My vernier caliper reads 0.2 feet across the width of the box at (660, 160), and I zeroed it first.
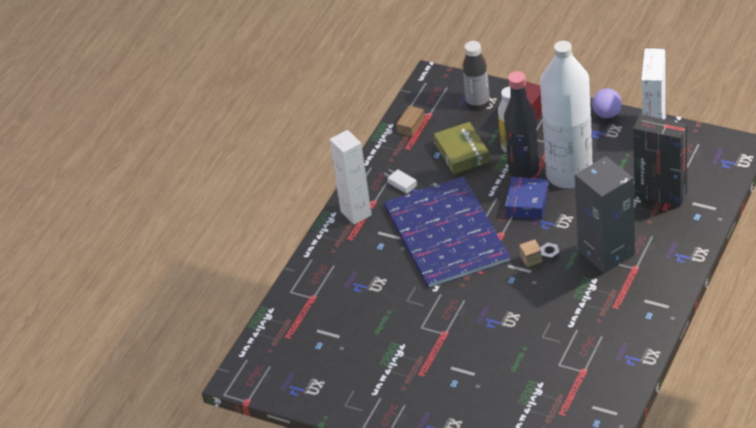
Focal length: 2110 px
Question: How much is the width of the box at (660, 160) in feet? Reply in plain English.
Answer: 0.2 feet wide.

